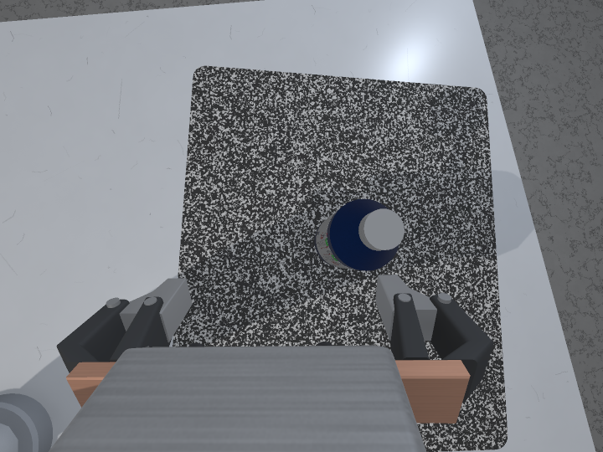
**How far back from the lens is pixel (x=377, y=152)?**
0.354 m.

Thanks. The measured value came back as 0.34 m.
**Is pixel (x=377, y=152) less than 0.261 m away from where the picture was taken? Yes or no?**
No.

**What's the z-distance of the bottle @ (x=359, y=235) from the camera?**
0.2 m.

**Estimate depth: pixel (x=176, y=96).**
0.326 m.

